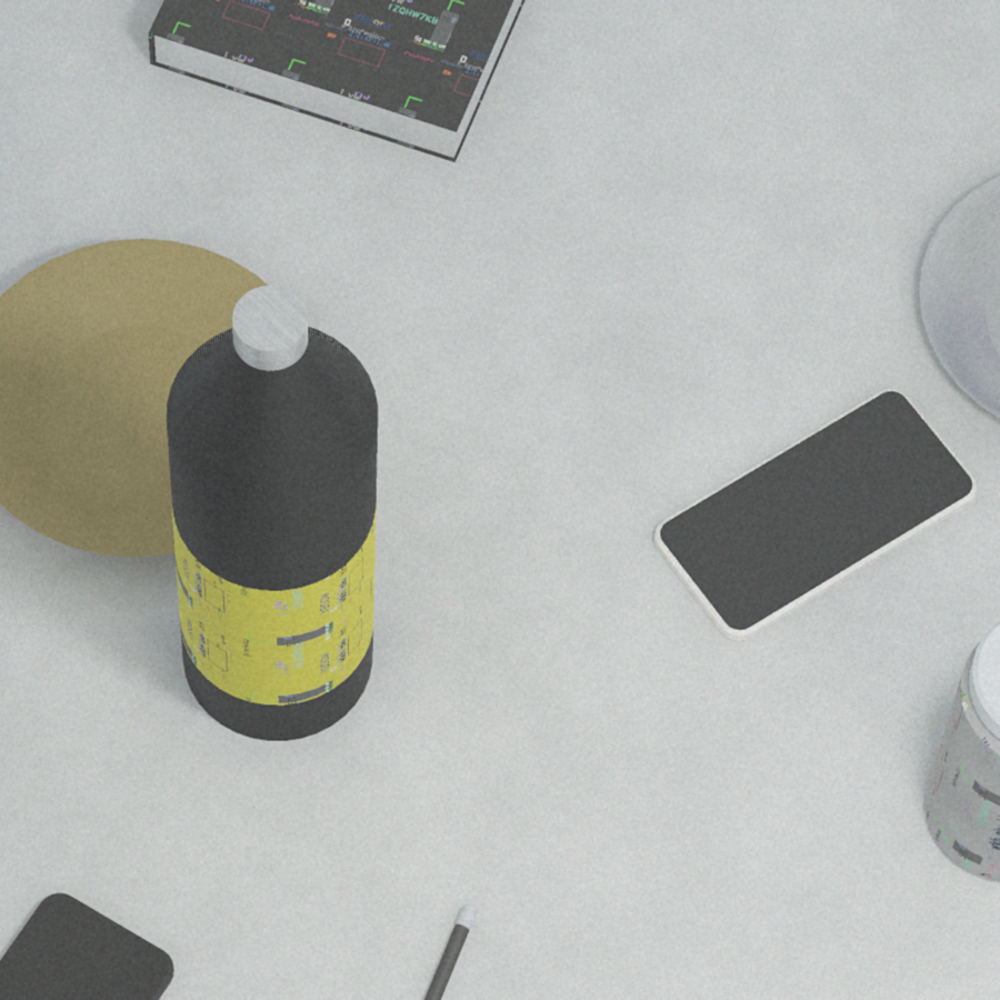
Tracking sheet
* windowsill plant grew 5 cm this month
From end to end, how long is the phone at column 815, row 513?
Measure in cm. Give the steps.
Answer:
Depth ≈ 201.8 cm
Endpoints: (689, 589), (940, 437)
Size in pixels = √((940 - 689)² + (589 - 437)²) = 293 px
Focal length ≈ 4320 px
True size = depth × size in pixels / focal length = 201.8 × 293 / 4320 = 13.7 cm
